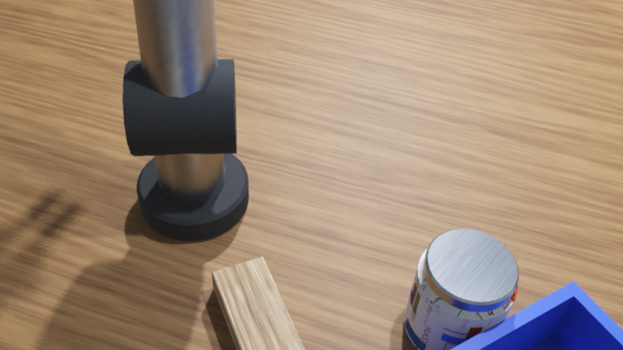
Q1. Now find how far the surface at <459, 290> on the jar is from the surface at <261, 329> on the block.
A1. 18.6 centimeters

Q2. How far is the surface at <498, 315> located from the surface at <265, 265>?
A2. 23 centimeters

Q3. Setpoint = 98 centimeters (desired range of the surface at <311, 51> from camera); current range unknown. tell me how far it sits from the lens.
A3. 96.6 centimeters

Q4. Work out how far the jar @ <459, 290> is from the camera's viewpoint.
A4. 56 centimeters

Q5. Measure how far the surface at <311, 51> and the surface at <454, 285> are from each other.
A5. 50.3 centimeters

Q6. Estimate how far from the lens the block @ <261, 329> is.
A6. 61.3 centimeters

